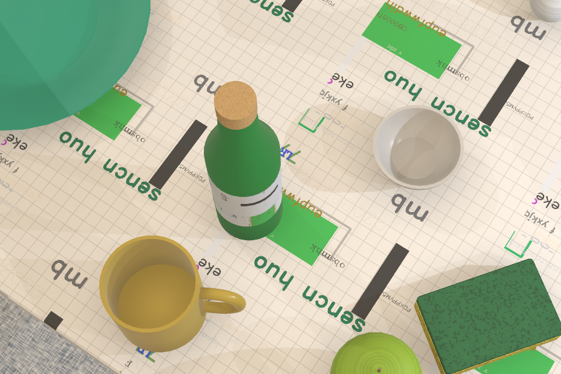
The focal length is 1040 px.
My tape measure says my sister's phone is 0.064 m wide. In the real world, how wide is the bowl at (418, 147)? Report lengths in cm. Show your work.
Distance from the camera ≈ 93.4 cm
Edges: (386, 115), (449, 178)
Apparent size = √((449 − 386)² + (178 − 115)²) = 89 px
True size = distance from the camera × apparent size / focal length = 93.4 × 89 / 1040 = 8.0 cm
